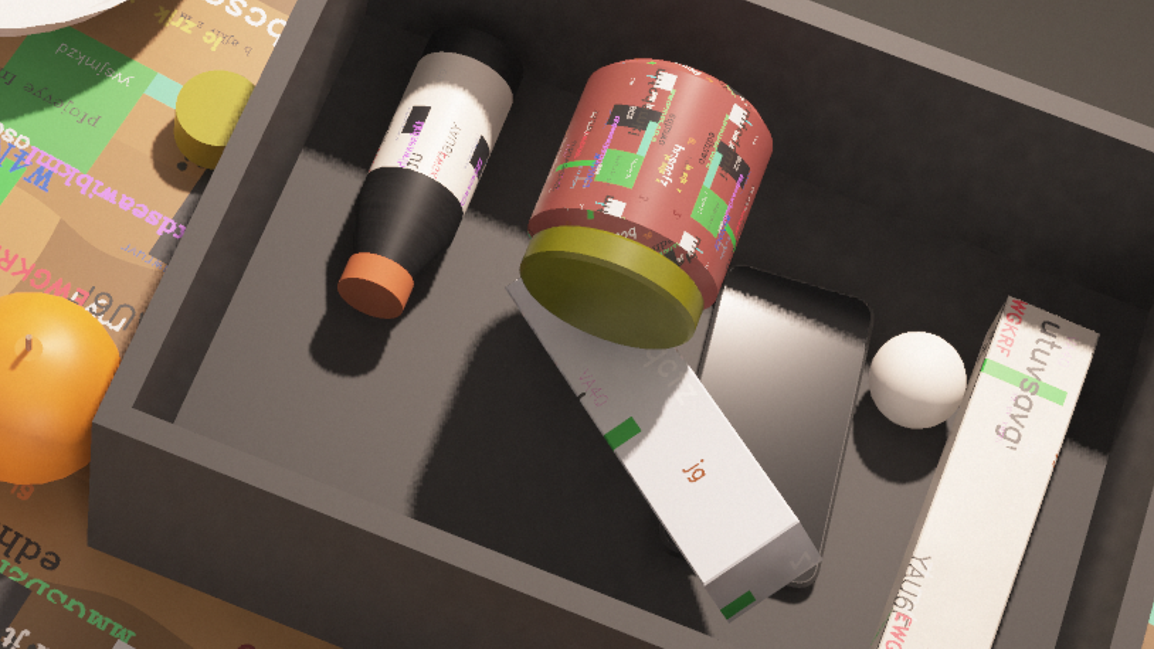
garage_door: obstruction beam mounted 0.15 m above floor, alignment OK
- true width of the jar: 0.08 m
